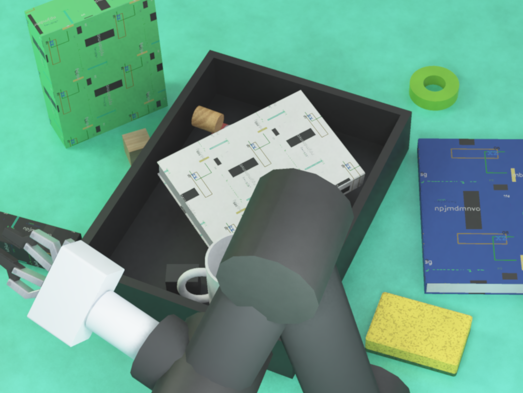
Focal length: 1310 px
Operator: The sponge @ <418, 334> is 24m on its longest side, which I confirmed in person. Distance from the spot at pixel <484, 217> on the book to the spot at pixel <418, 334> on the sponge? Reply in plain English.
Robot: My estimate is 0.21m.
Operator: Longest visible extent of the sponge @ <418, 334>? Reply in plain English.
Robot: I think there's been a mix-up: it looks like 0.12m, not 24m.
